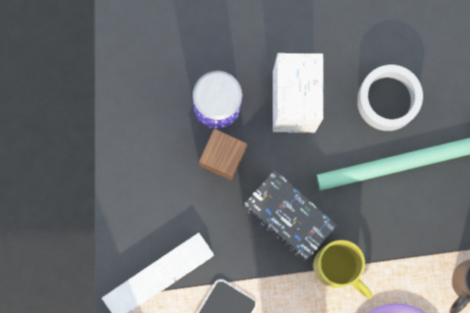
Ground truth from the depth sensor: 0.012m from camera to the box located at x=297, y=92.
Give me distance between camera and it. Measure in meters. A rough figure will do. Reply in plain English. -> I think there's been a mix-up: it looks like 2m, not 0.012m.
